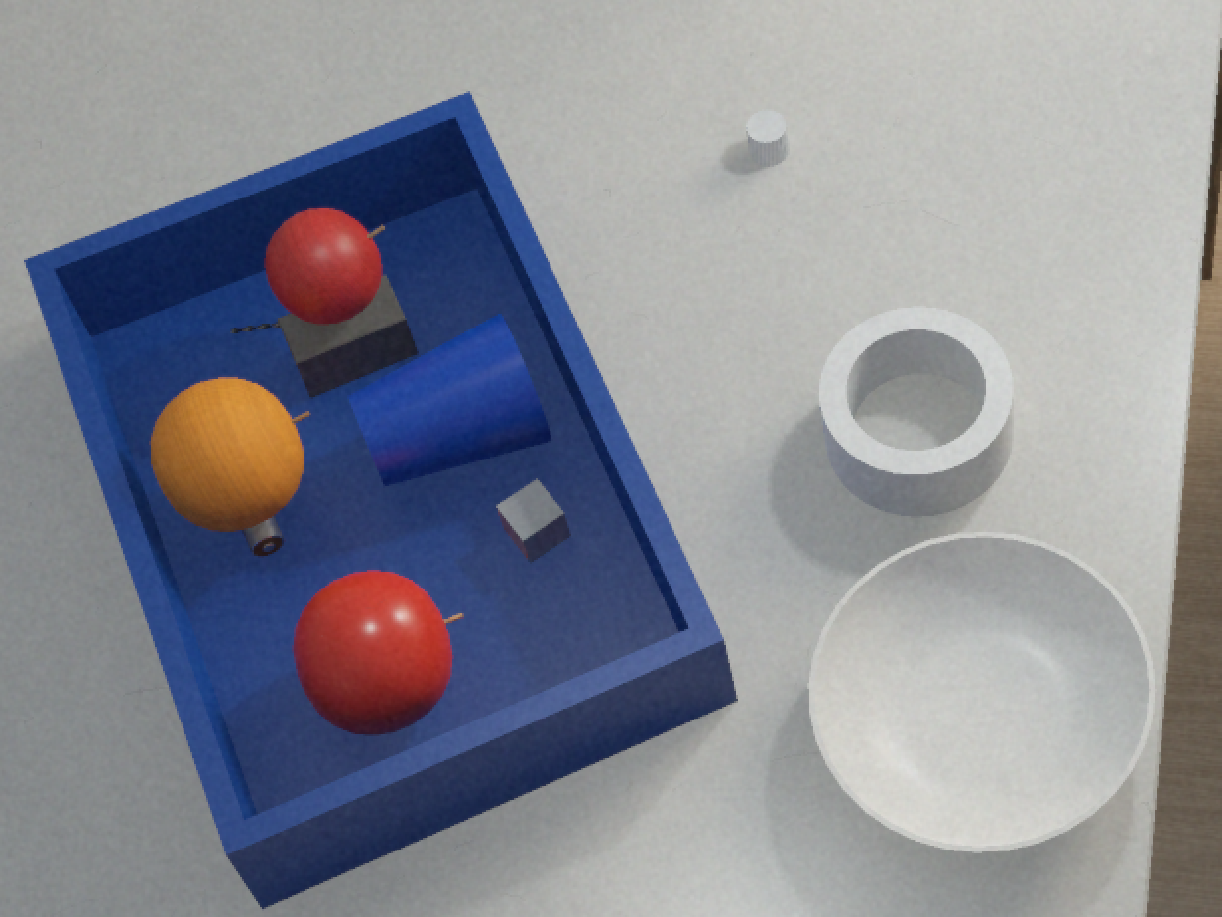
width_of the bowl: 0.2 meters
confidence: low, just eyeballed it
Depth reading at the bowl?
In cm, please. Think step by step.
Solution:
Actual size: about 17.6 cm
Edge pixels: (810, 691), (1153, 691)
Size in the image = 1153 - 810 = 343 px
Focal length: about 2810 px
Depth = focal length * actual size / size in the image = 2810 * 17.6 / 343 = 144.2 cm
